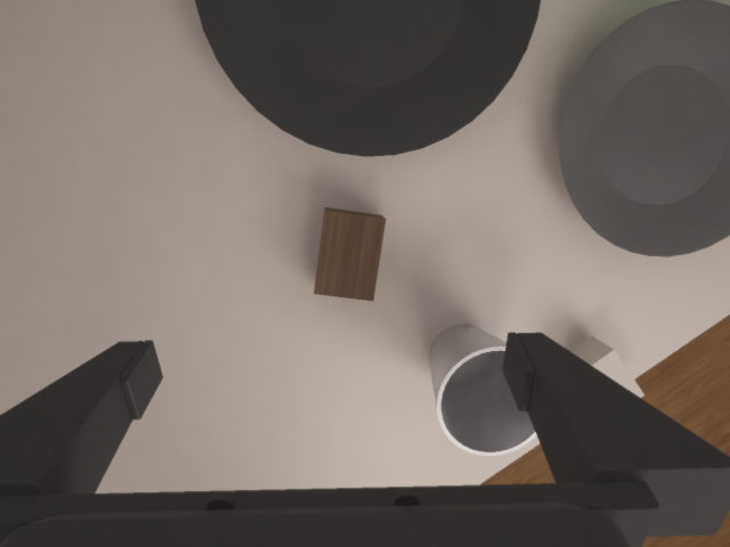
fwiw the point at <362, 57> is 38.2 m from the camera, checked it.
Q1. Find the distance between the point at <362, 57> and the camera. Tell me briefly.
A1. Roughly 38.2 centimetres. The 38.2 m figure must have the wrong number or unit.

